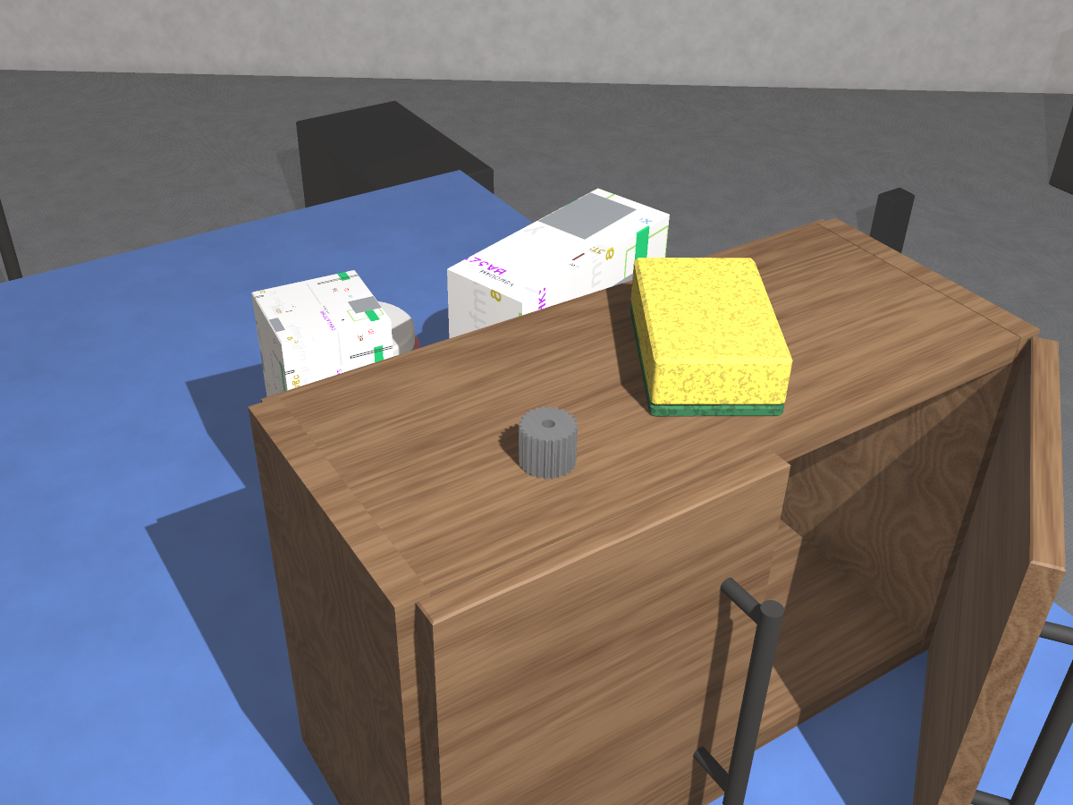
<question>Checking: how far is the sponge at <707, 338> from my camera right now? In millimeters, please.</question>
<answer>539 mm</answer>
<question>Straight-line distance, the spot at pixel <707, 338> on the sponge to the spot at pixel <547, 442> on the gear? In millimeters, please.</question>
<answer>103 mm</answer>
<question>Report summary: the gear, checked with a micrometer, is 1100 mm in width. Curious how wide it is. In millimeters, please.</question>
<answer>I think there's been a mix-up: it looks like 25 mm, not 1100 mm.</answer>
